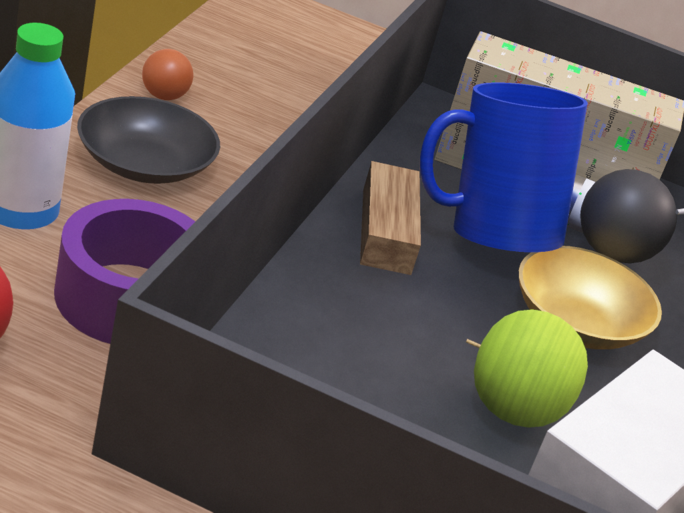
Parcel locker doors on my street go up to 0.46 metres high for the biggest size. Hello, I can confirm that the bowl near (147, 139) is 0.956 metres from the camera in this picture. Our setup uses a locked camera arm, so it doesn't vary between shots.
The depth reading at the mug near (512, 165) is 0.879 metres.
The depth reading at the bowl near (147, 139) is 0.956 metres.
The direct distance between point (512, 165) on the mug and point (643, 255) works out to 0.111 metres.
